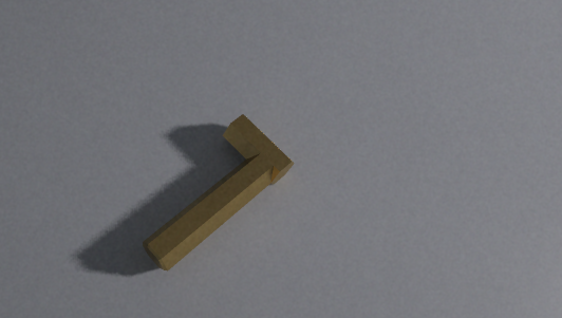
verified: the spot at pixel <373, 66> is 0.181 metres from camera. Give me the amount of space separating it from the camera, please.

0.181 metres

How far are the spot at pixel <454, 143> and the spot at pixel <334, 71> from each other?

0.05 metres

